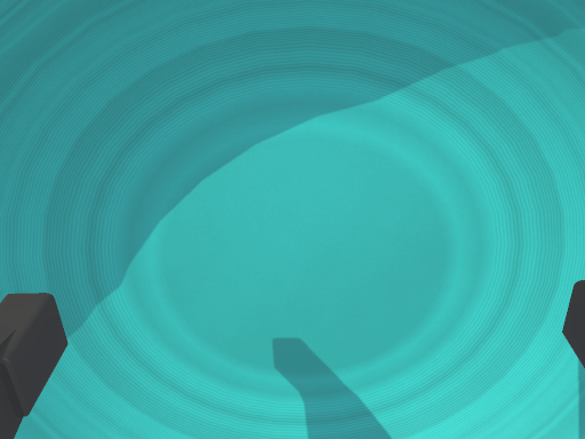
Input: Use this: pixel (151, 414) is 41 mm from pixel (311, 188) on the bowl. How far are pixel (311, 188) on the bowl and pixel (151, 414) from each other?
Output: 41 mm
